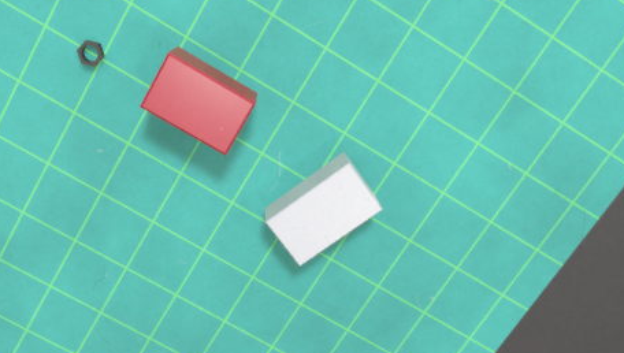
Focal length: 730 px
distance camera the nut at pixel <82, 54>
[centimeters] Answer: 30.7
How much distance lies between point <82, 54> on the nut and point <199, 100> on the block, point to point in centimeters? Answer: 6.1
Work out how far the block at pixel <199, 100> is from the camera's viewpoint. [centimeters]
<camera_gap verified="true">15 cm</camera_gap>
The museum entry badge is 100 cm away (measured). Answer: 15
